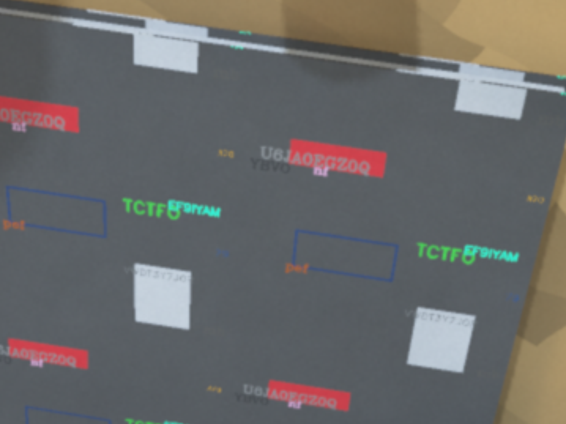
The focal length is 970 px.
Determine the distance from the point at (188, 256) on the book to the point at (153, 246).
0.8 centimetres
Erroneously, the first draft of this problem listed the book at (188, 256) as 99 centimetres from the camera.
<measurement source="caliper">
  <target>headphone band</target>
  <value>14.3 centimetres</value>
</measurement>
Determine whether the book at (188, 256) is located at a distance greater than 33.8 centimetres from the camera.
no
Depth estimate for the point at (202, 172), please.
20.8 centimetres
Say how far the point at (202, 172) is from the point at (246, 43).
2.9 centimetres
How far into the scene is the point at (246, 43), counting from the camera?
20.1 centimetres
